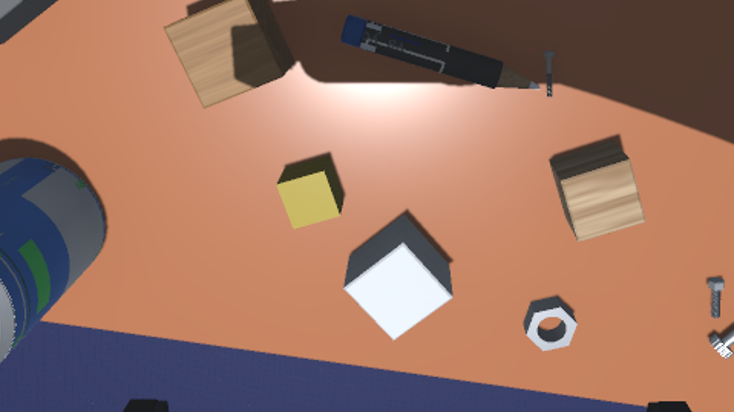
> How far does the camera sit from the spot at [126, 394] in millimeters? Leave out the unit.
1367
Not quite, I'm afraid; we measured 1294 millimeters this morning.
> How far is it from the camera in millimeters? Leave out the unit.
1294
